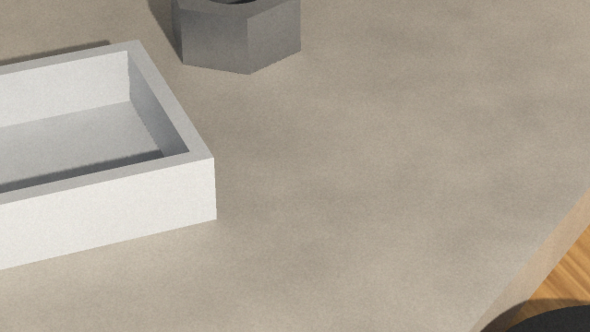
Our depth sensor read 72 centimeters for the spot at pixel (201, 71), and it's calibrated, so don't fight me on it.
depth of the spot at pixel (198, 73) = 72 centimeters
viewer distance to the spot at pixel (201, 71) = 72 centimeters
